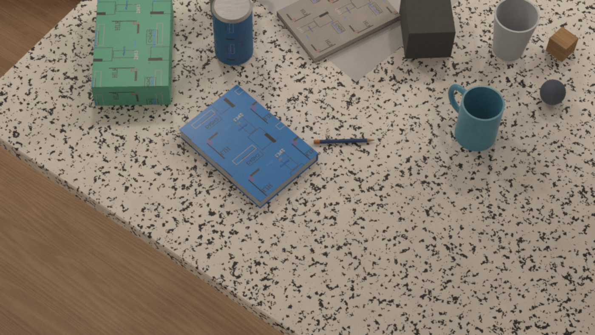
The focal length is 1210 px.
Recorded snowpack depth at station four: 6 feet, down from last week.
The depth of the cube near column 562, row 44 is 7 feet.
